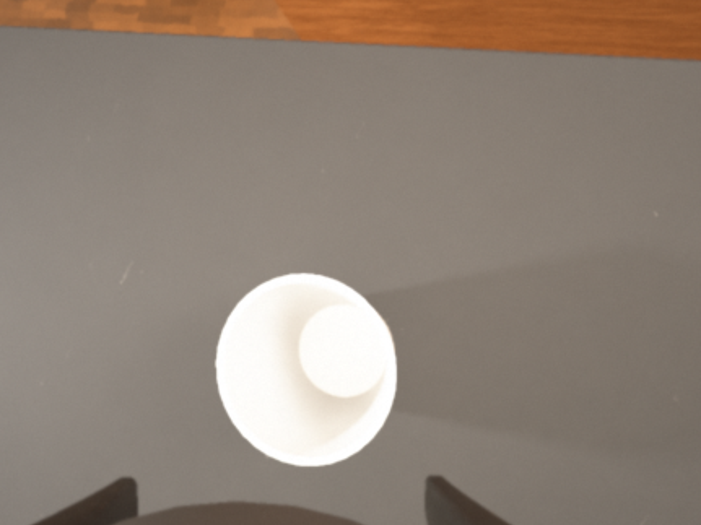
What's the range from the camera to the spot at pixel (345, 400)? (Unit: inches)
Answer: 11.7 inches
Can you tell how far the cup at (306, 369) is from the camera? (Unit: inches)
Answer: 12.3 inches
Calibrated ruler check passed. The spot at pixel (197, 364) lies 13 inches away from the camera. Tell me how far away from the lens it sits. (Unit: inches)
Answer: 13 inches
